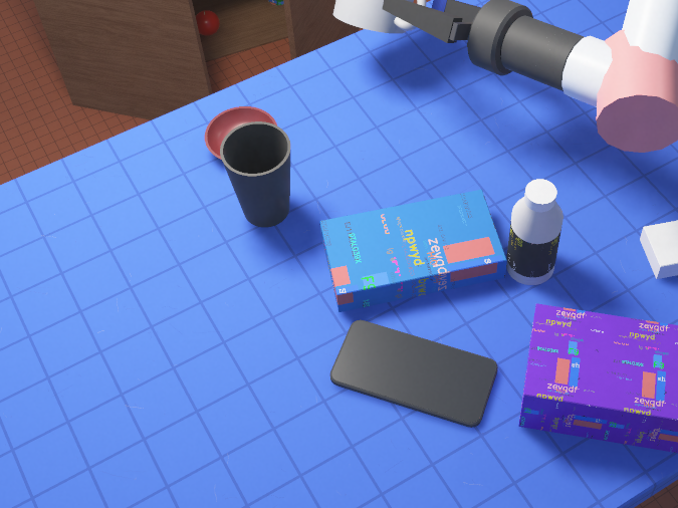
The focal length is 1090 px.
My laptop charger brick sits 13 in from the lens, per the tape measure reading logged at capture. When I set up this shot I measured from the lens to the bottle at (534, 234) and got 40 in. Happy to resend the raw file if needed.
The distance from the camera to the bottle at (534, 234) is 40 in.
